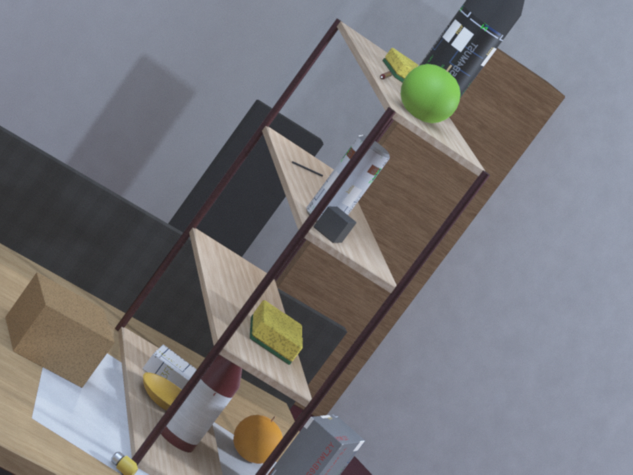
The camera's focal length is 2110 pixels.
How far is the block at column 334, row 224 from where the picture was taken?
2.88m from the camera.
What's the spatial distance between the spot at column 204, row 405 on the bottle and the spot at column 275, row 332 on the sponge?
Looks like 0.16m.
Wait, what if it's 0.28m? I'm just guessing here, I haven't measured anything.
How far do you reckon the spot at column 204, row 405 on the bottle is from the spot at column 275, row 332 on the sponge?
Estimated: 0.16m.
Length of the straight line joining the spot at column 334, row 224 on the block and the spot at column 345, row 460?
It comes to 0.42m.
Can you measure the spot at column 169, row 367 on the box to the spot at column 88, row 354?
The distance is about 0.25m.
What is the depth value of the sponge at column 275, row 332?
Somewhere near 3.01m.
